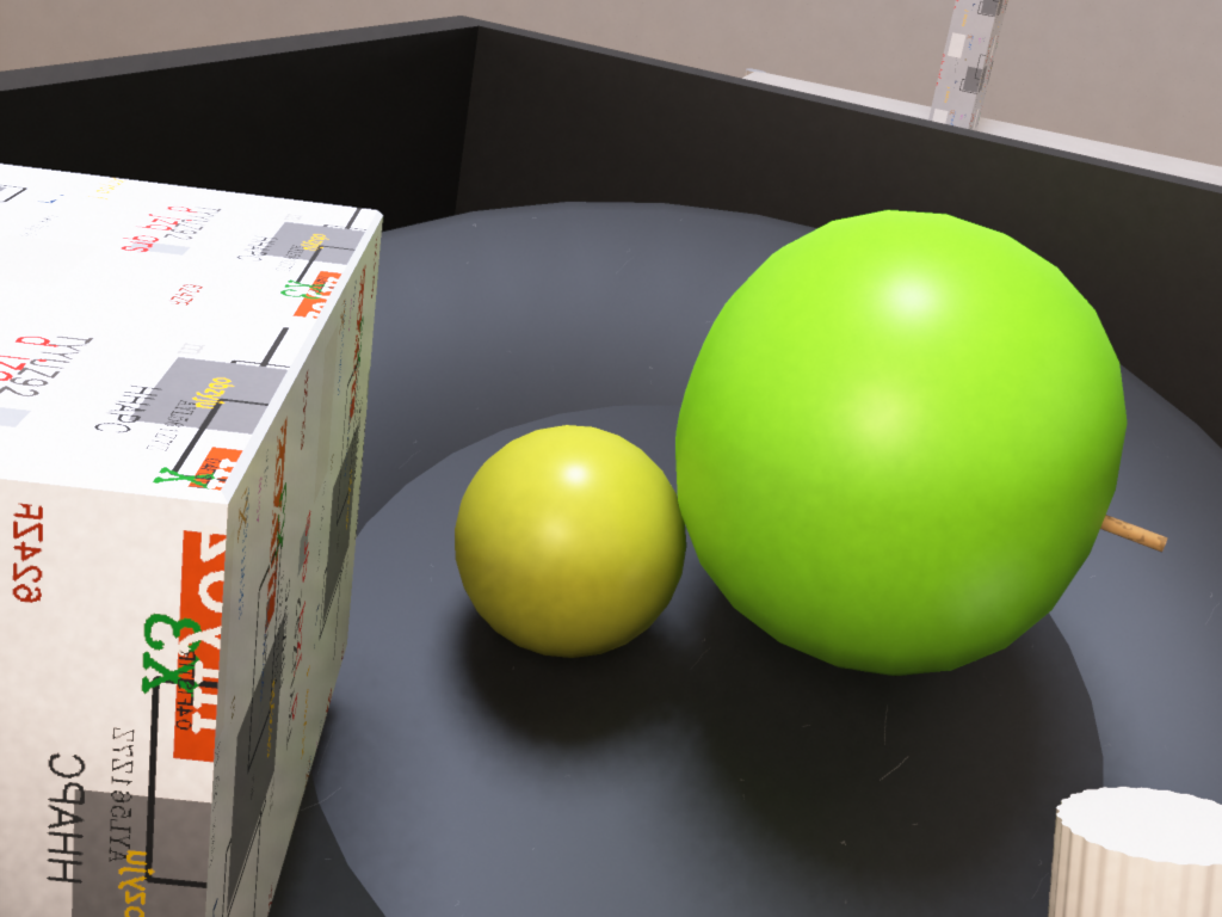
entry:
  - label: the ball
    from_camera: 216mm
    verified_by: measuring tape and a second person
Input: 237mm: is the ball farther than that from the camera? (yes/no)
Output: no
